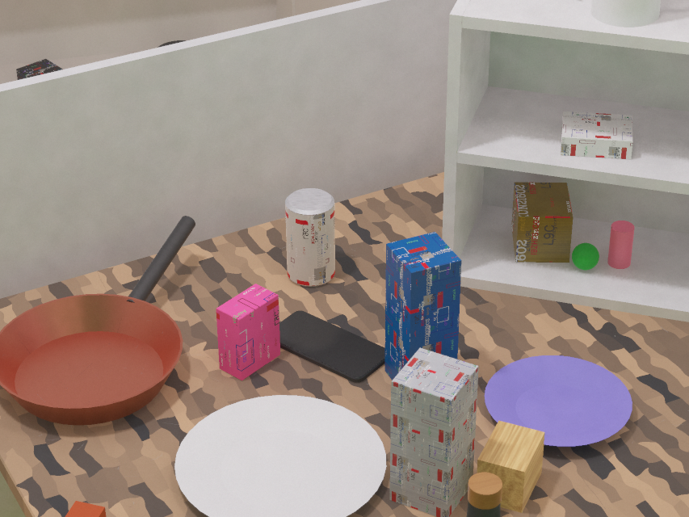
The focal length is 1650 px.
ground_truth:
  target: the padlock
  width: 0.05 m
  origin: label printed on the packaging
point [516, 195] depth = 2.26 m
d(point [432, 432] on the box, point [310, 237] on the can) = 0.48 m
